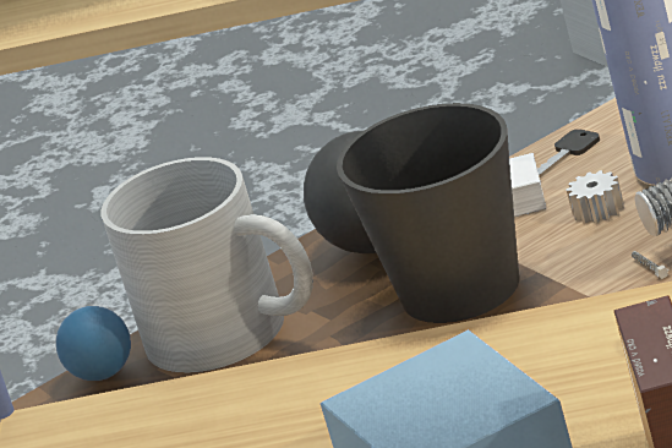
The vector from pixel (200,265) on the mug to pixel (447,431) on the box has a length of 0.2 meters.
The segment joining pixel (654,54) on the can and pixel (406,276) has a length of 0.2 meters.
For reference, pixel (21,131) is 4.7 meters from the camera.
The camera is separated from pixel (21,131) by 4.7 meters.
